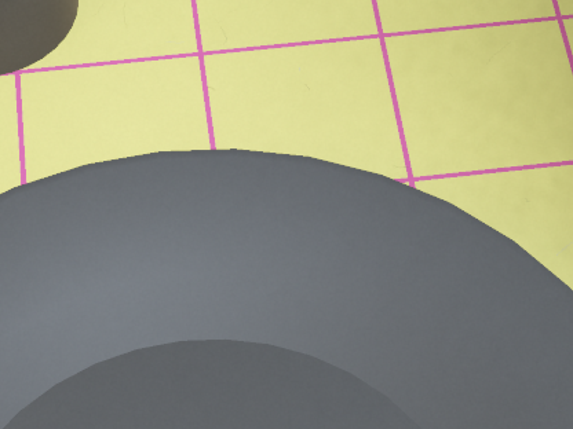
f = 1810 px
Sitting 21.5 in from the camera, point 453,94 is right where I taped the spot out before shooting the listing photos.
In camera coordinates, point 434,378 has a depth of 18.9 in.
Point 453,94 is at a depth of 21.5 in.
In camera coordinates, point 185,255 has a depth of 19.6 in.
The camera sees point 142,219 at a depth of 19.7 in.
